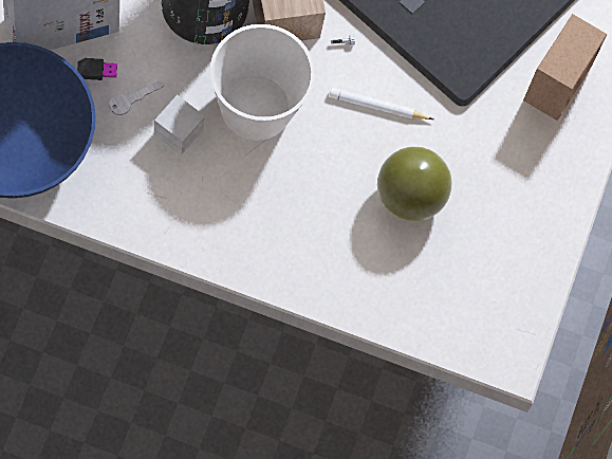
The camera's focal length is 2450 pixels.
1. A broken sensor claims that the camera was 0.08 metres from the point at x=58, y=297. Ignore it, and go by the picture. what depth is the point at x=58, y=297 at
approx. 2.99 metres
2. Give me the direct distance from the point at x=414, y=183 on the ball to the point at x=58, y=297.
approx. 1.02 metres
